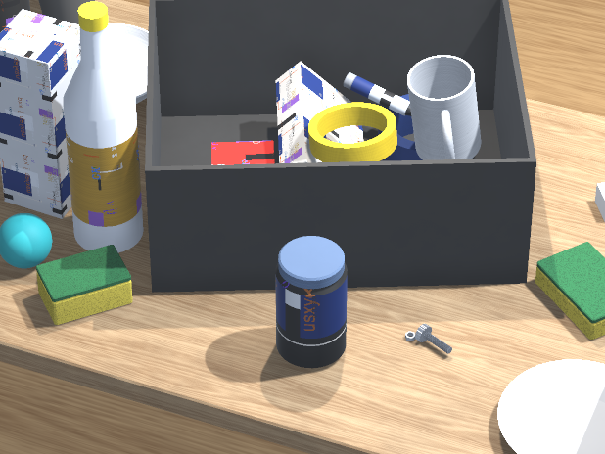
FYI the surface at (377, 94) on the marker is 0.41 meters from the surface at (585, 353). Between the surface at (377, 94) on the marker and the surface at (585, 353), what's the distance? 0.41 meters
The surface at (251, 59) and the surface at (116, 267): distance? Approx. 0.34 meters
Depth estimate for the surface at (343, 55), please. Approx. 2.67 meters
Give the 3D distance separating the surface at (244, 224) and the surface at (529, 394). Approx. 0.35 meters
